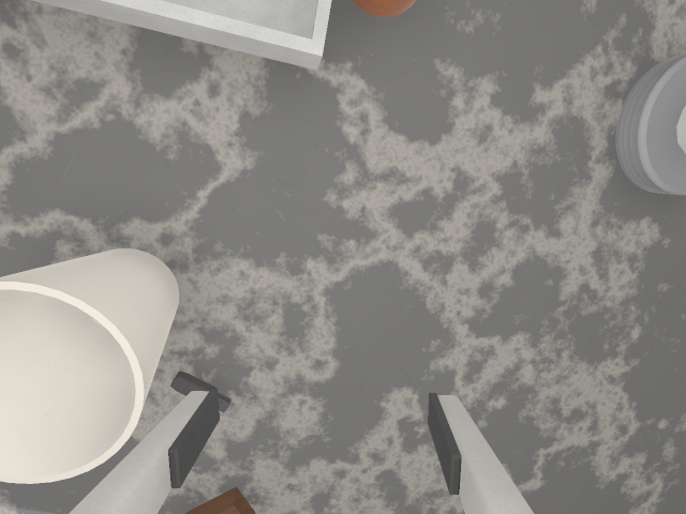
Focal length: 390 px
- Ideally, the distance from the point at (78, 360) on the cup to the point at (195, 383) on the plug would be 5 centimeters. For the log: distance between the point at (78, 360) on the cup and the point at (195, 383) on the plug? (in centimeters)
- 6.8 centimeters
